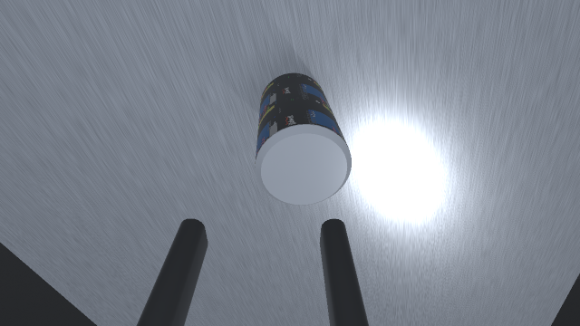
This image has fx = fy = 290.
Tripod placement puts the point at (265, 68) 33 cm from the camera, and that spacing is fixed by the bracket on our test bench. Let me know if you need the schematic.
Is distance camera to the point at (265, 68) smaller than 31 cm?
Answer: no
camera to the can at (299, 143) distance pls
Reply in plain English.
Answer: The camera is 21.7 cm from the can at (299, 143).
